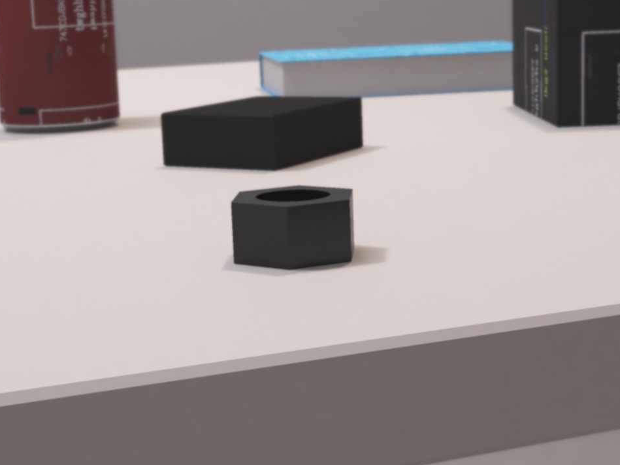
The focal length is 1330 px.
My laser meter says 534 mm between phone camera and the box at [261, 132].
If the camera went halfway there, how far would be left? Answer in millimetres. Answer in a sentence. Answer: Going by the figure you gave, it's 267 mm.
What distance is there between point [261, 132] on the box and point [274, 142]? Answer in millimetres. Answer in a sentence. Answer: Measured in 3D, the distance from point [261, 132] on the box to point [274, 142] is 7 mm.
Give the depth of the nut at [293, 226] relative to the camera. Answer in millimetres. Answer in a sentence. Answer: Relative to the camera, the nut at [293, 226] sits at a depth of 349 mm.
